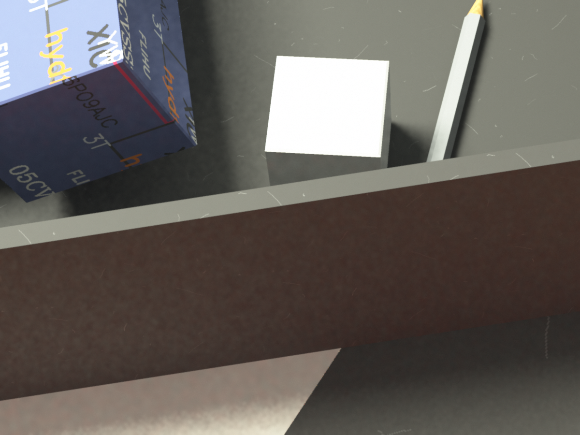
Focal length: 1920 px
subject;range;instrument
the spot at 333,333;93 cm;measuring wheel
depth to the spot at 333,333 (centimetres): 93
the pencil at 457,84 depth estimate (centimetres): 100
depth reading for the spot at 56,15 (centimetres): 89
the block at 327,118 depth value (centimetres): 94
